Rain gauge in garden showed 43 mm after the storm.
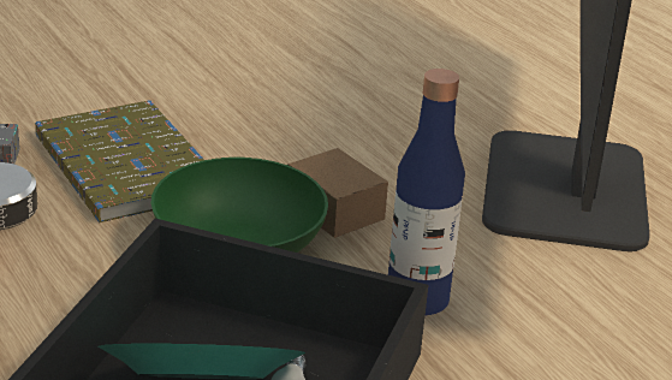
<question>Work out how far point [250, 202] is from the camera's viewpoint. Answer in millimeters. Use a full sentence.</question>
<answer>Seen from the camera, point [250, 202] lies at a depth of 1354 mm.</answer>
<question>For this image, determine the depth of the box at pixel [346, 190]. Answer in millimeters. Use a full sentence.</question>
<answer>The camera sees the box at pixel [346, 190] at a depth of 1321 mm.</answer>
